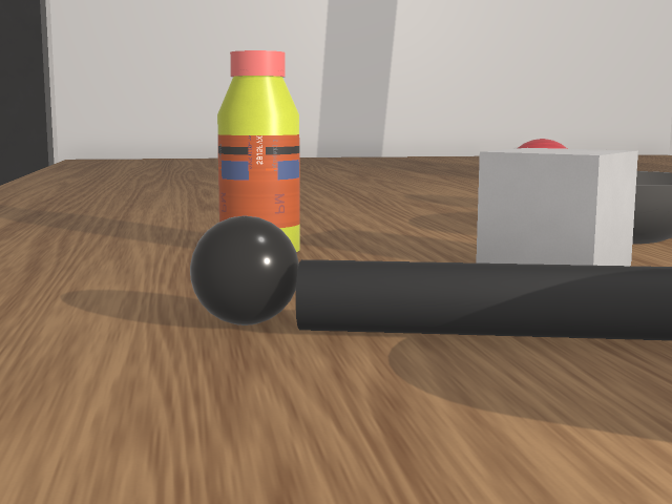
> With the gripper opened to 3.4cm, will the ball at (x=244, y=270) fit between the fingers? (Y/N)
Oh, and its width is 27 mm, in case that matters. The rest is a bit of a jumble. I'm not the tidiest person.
Y
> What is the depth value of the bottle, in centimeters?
32
